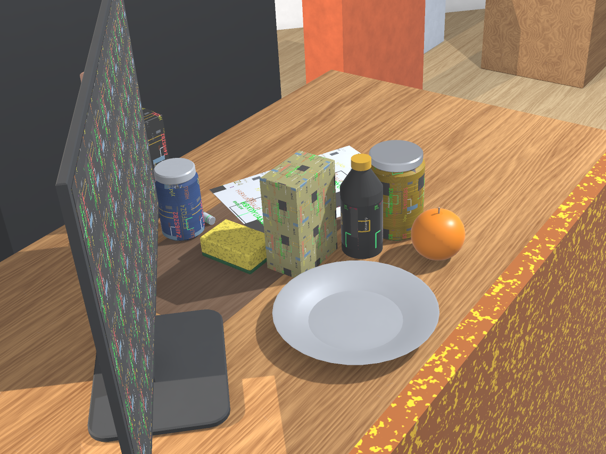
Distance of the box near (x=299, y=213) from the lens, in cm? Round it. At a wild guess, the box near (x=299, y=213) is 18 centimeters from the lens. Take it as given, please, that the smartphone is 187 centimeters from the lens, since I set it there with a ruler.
114 centimeters.
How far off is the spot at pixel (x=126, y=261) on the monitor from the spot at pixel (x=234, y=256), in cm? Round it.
42 centimeters.
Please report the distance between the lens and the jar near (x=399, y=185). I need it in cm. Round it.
121 centimeters.
